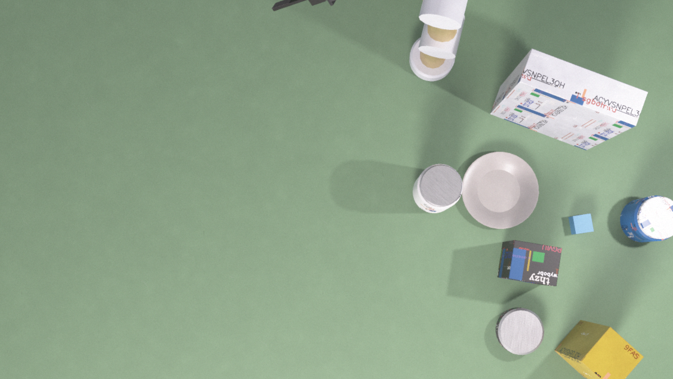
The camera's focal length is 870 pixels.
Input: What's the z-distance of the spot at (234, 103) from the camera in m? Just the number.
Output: 1.67
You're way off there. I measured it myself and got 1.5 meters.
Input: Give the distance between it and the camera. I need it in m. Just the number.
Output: 1.5
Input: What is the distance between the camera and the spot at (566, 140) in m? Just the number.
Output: 1.47
